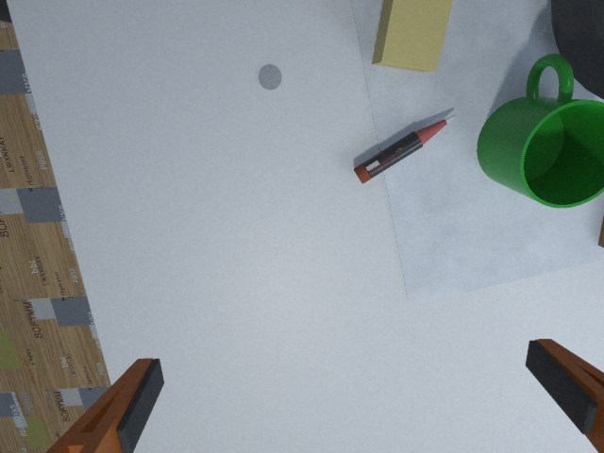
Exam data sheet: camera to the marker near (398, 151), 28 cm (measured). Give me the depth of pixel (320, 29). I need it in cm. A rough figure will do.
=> 26
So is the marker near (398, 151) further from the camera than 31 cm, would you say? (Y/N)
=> N
